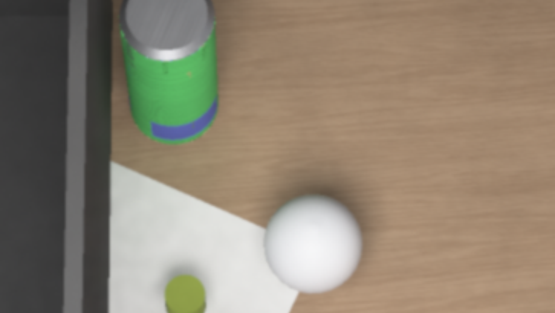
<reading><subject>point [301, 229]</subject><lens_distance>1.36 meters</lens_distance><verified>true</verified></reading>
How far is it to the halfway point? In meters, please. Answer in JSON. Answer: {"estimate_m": 0.68}
